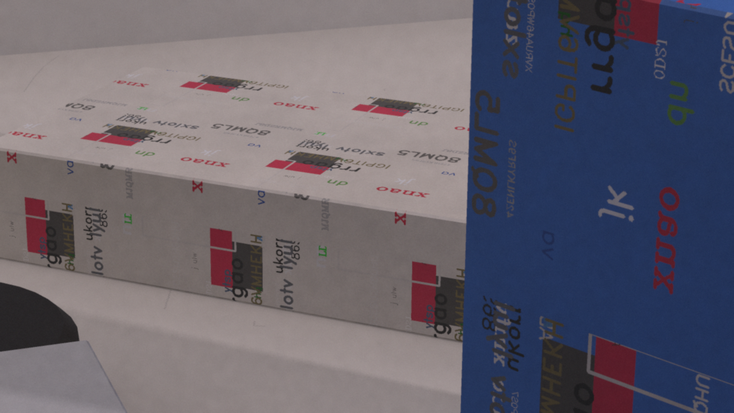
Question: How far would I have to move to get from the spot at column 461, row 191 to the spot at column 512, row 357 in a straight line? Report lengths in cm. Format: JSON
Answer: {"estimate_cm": 23.3}

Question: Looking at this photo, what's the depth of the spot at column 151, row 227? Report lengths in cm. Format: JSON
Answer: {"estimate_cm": 62}

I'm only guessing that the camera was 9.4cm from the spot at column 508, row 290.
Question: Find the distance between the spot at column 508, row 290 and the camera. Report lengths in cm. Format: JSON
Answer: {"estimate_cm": 36.5}

